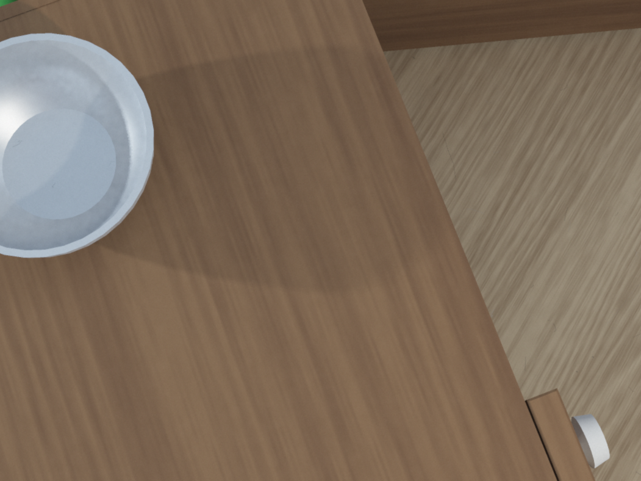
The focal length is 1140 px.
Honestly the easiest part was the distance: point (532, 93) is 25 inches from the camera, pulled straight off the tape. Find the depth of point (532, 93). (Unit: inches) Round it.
25 inches.
